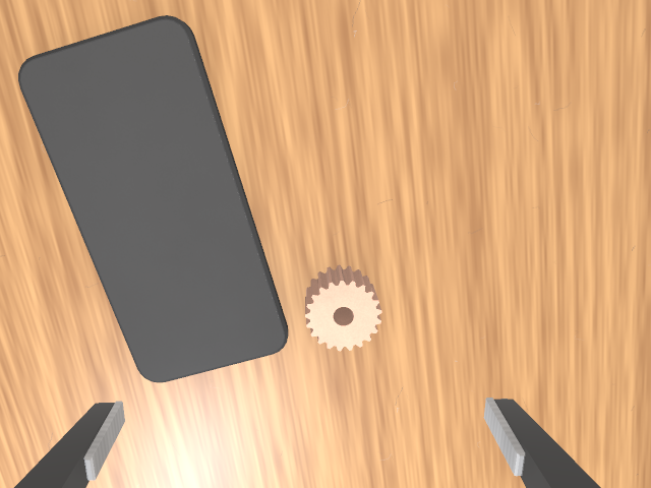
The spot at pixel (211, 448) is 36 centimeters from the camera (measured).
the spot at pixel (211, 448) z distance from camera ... 36 centimeters.
